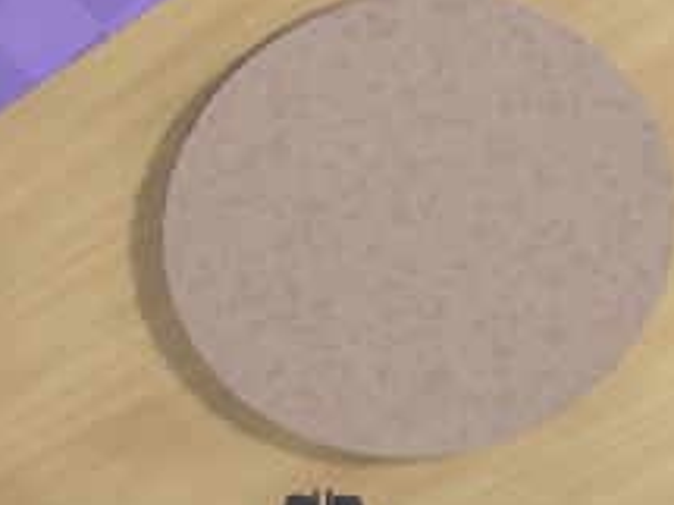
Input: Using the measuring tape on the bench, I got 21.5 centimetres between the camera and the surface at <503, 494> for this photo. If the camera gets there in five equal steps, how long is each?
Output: 4.3 centimetres.
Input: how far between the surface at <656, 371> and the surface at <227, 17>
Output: 7.6 centimetres.
